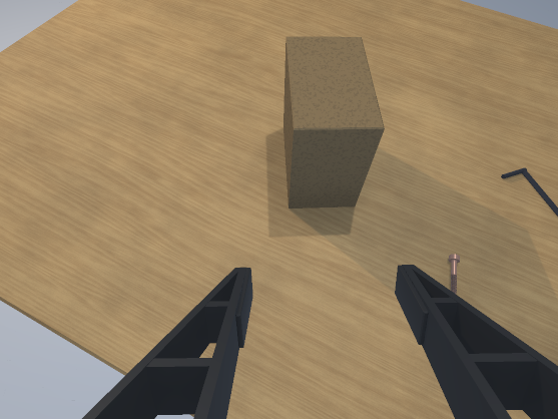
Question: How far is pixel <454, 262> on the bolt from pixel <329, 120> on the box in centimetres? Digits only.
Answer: 14

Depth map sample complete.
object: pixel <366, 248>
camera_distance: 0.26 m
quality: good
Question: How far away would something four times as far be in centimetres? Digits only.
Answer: 104

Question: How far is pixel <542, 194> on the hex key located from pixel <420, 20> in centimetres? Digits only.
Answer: 25.2

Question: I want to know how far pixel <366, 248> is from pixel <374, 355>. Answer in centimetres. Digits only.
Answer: 7.6

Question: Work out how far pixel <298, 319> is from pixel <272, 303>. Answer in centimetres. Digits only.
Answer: 2

